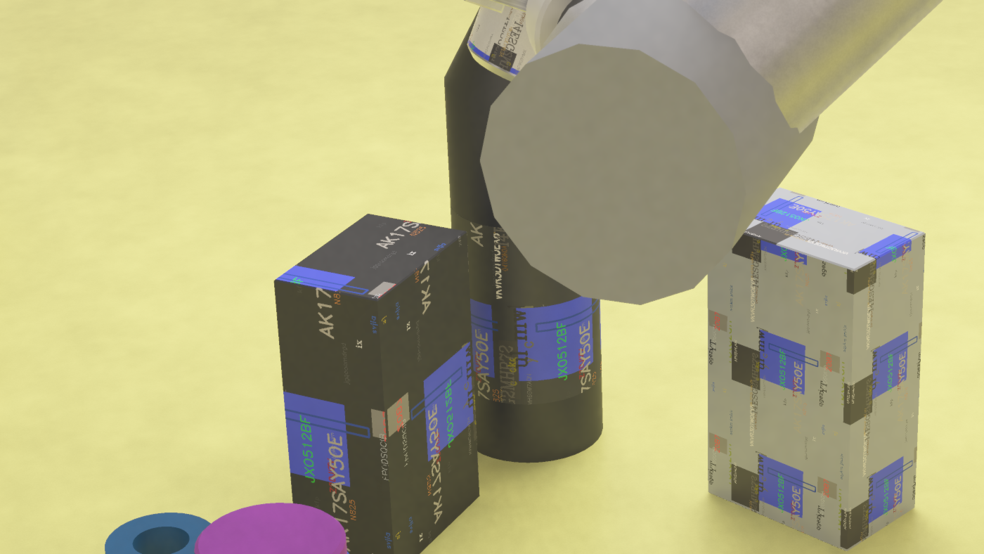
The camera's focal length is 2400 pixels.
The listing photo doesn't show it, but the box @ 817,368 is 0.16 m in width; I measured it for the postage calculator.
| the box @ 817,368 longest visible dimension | 0.25 m |
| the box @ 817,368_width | 0.16 m |
